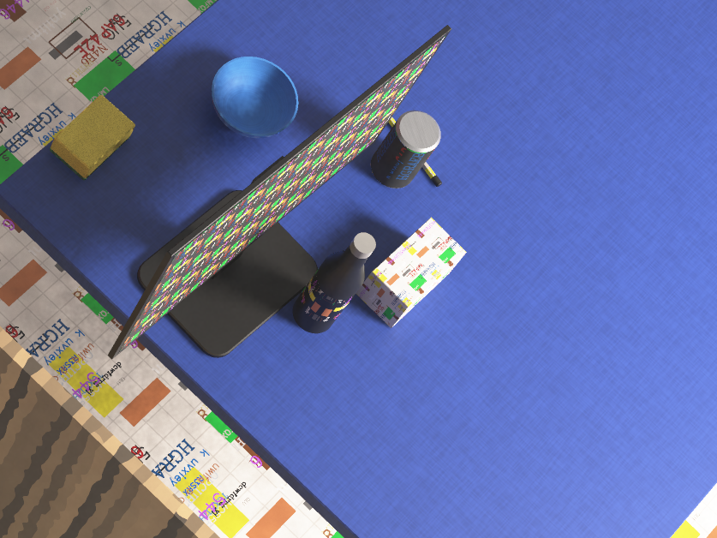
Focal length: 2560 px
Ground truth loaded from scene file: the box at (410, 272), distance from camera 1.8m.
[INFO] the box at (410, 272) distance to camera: 1.8m.
